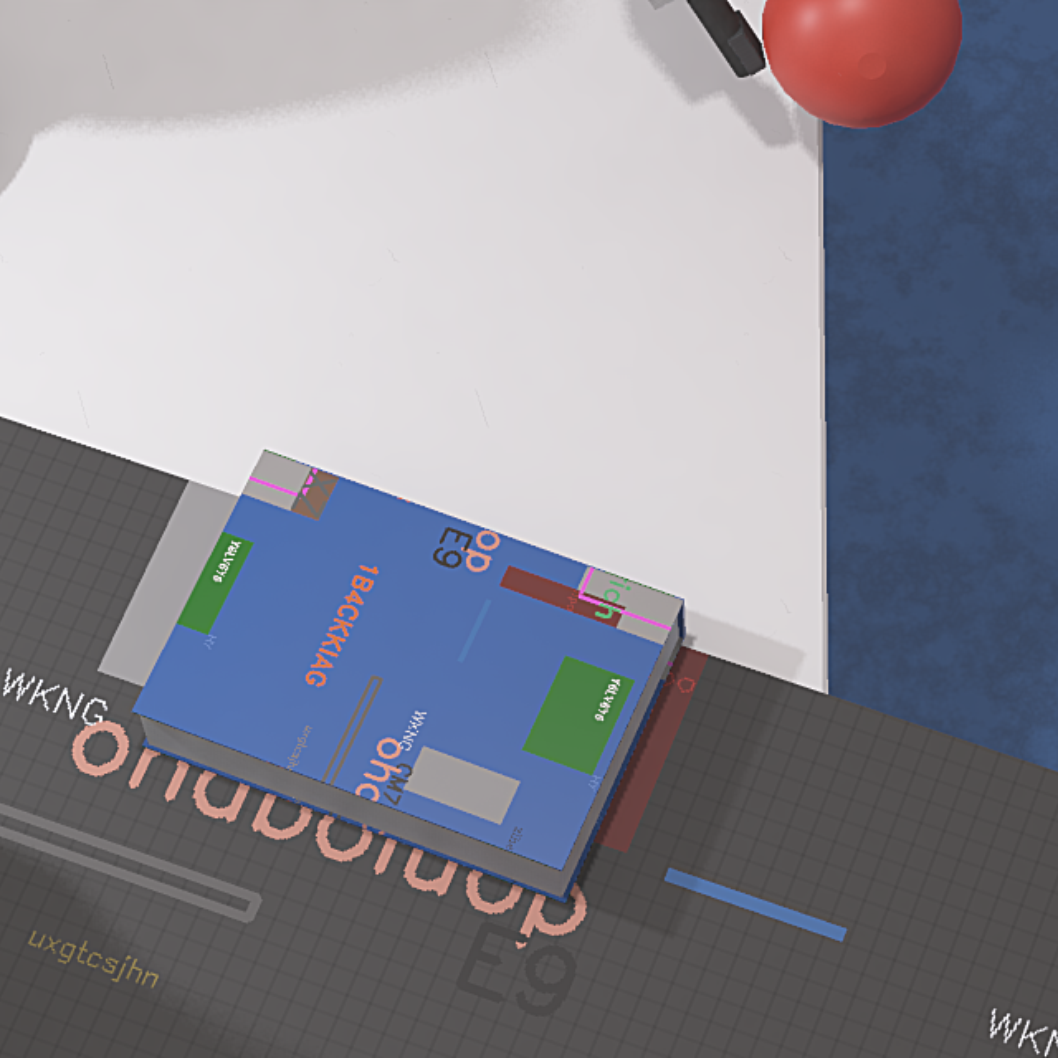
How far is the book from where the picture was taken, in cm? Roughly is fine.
171 centimeters
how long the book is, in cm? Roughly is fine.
18 centimeters
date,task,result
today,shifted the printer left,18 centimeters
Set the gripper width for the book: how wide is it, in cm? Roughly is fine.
12 centimeters
